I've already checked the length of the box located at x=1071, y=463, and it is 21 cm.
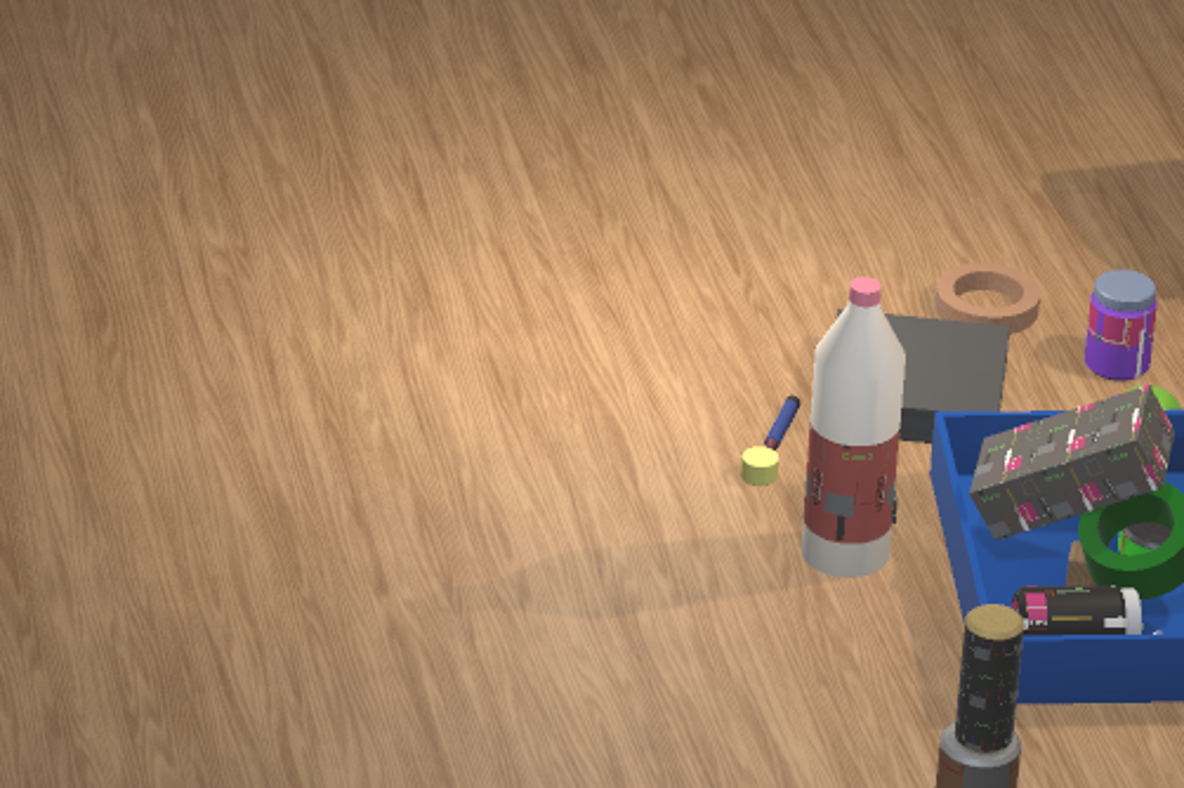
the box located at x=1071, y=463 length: 21 cm
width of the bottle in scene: 9 cm
